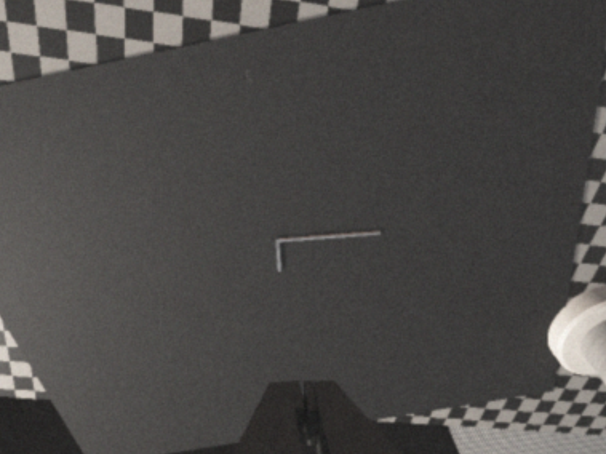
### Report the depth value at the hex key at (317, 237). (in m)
0.421m

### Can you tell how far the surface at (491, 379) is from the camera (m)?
0.515m

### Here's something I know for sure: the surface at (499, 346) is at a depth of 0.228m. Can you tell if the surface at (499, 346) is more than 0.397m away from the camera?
no

